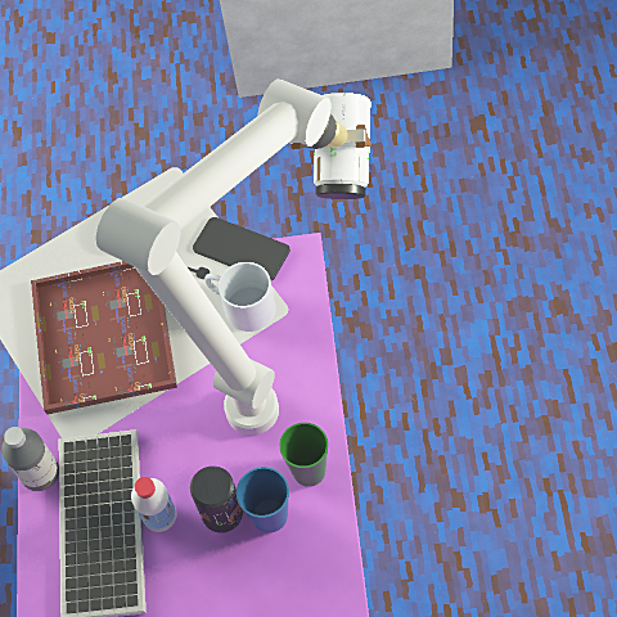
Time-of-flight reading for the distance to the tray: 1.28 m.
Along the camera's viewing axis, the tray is 1.28 m out.
